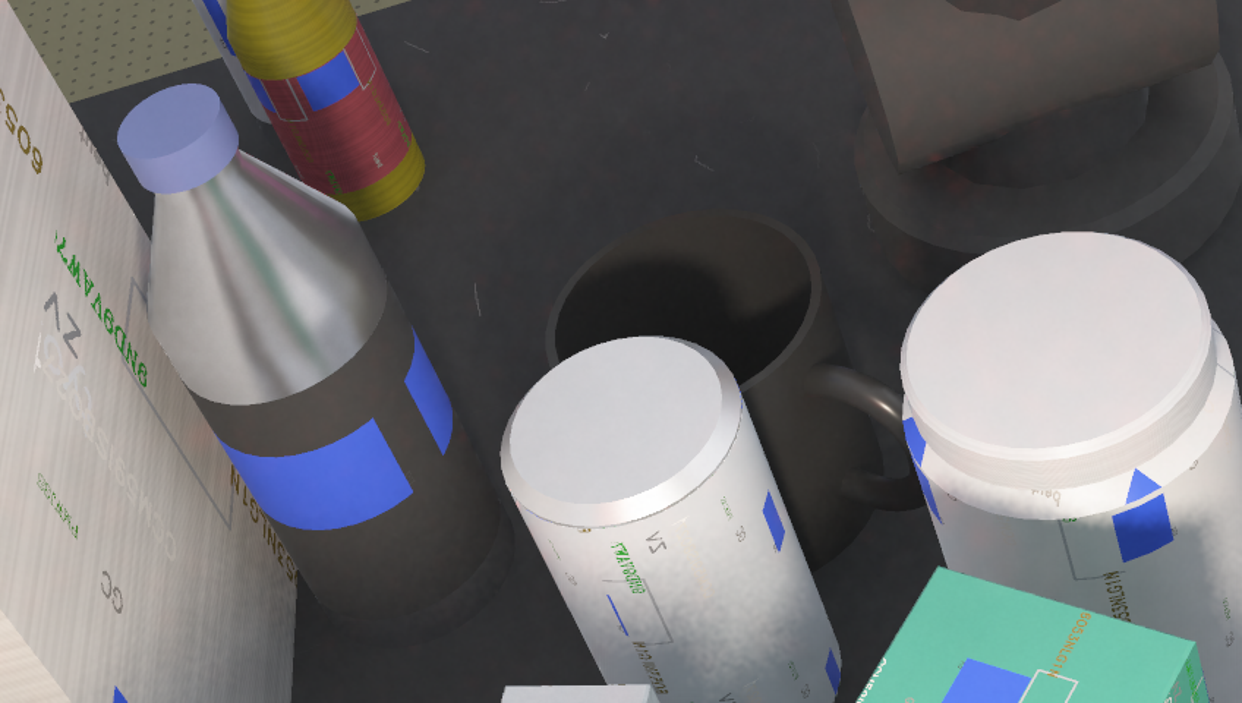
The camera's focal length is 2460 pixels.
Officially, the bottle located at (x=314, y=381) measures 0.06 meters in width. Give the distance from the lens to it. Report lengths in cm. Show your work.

Physical span ≈ 6.0 cm (given)
Edge pixels: (204, 413), (403, 310)
Span in the image = sqrt((403 - 204)^2 + (413 - 310)^2) = 224 px
Distance from the camera = focal length * physical span / span in the image = 2460 * 6.0 / 224 = 65.9 cm
